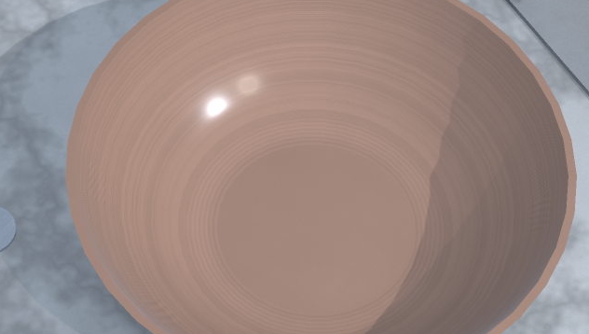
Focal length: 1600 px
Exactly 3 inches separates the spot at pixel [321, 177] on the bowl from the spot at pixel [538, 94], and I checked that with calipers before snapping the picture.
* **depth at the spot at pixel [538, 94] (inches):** 19.7
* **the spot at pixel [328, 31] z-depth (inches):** 21
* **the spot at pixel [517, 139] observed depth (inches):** 20.1
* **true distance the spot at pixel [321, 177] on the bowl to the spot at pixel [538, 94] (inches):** 3
